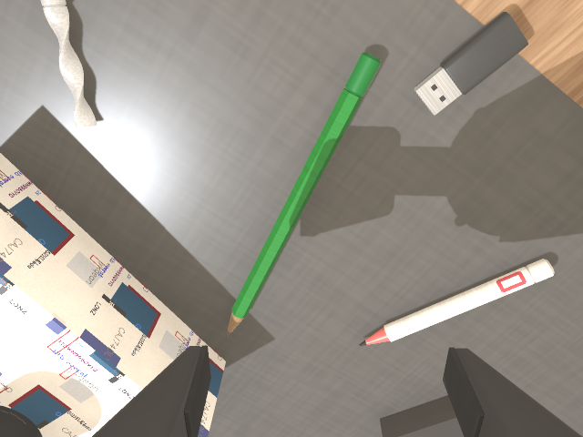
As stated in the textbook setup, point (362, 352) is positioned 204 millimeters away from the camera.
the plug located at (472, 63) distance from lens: 140 millimeters
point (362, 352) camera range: 204 millimeters
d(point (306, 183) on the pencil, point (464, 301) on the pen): 82 millimeters
